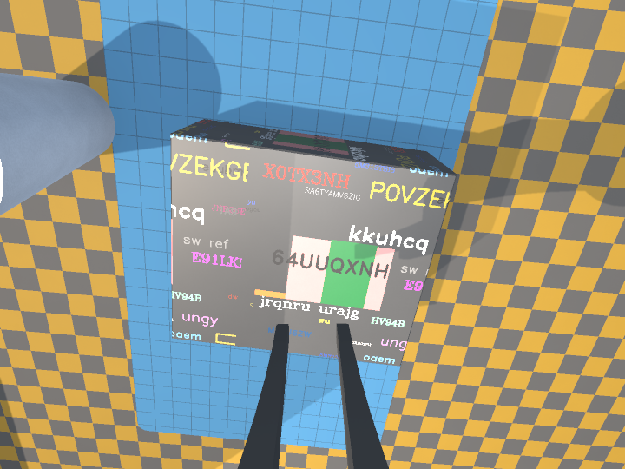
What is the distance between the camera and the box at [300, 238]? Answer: about 0.211 metres
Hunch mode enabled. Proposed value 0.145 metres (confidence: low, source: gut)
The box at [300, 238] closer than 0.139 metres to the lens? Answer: no
